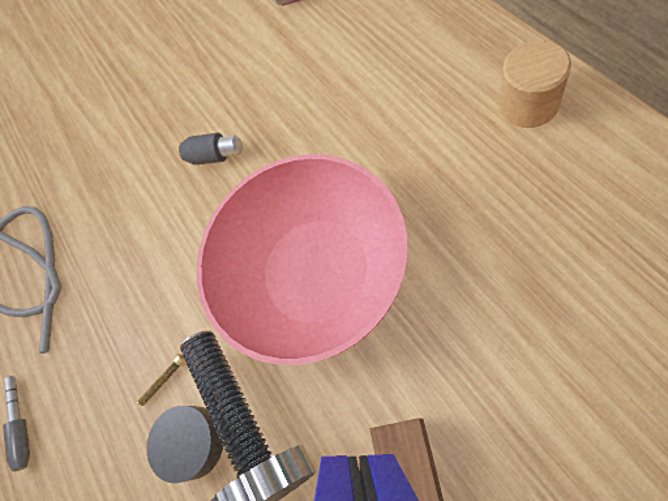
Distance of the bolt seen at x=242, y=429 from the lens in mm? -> Close to 223 mm.
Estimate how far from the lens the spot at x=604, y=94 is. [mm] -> It's 263 mm away.
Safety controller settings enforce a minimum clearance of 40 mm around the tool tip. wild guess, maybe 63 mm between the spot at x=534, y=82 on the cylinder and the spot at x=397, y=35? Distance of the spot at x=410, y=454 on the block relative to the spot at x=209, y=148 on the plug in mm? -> The distance is about 217 mm.
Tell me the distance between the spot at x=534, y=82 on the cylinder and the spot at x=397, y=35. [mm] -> It comes to 115 mm.
